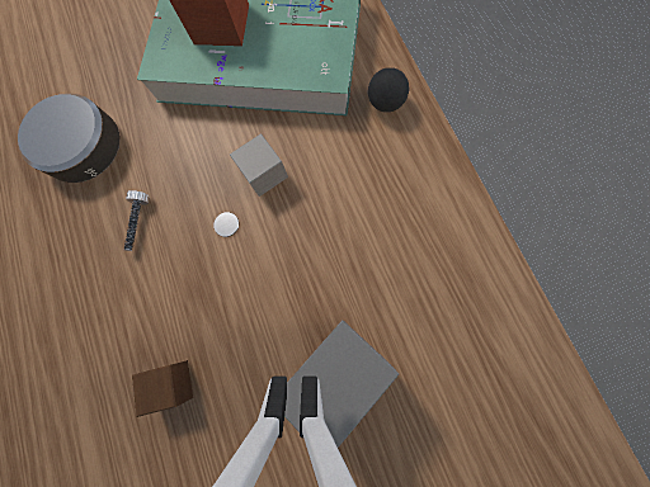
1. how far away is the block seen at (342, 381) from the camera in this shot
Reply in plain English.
The camera depth at the block seen at (342, 381) is 0.214 metres.
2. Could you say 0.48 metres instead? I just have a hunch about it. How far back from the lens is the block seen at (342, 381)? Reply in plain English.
Along the camera's viewing axis, the block seen at (342, 381) is 0.214 metres out.
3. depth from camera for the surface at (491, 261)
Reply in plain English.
The range from the camera to the surface at (491, 261) is 0.301 metres.
